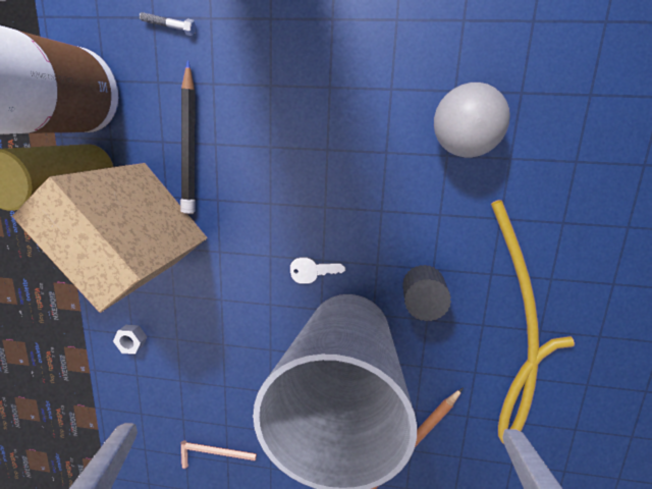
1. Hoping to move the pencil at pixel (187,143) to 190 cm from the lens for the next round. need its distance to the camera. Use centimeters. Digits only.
26
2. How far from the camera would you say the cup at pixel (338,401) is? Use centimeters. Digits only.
26
